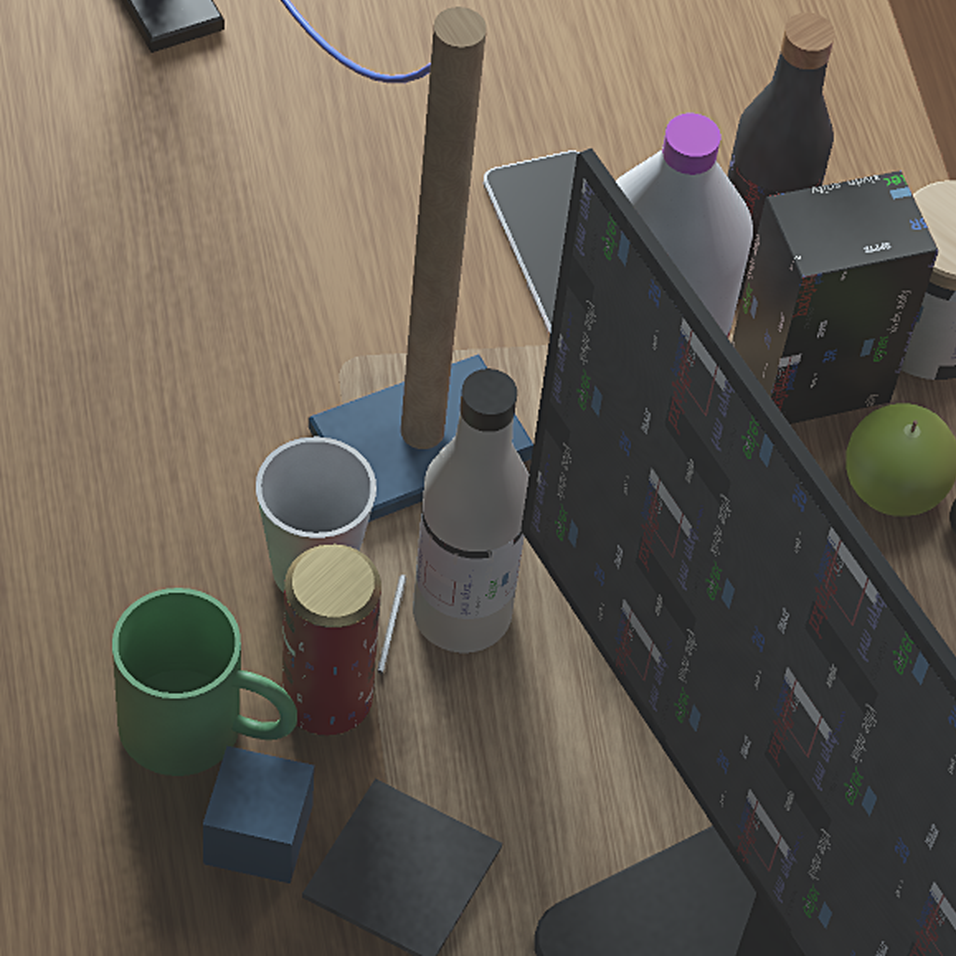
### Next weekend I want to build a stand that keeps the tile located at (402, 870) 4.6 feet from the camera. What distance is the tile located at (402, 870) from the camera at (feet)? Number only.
5.6

